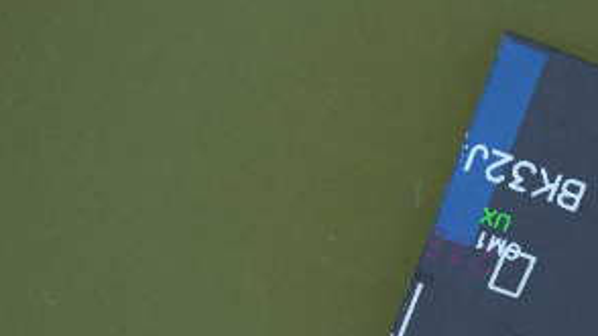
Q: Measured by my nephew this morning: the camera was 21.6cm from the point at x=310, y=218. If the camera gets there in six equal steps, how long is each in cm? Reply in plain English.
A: Going by the figure you gave, it's 3.6 centimeters.
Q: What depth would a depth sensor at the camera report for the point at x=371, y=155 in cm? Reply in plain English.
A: That's 20.4 centimeters.
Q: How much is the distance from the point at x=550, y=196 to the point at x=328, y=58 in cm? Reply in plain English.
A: Straight line: 7.8 centimeters.
